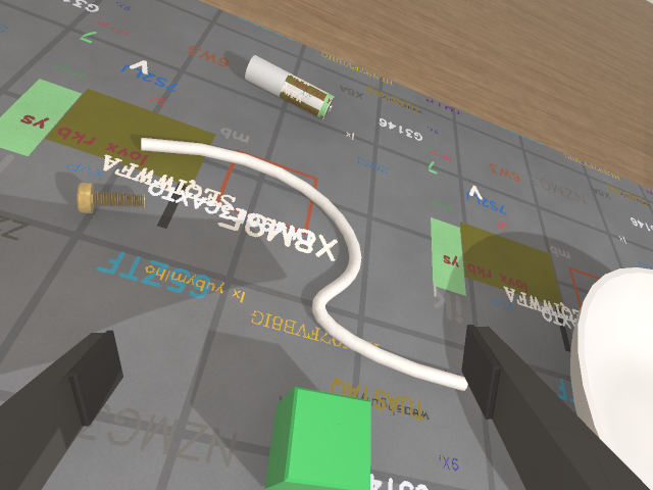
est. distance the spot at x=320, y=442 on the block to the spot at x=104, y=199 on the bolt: 118 millimetres.
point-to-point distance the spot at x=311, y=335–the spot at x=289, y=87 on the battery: 141 millimetres.
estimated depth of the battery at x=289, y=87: 230 millimetres.
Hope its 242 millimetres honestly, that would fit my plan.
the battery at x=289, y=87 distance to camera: 230 millimetres.
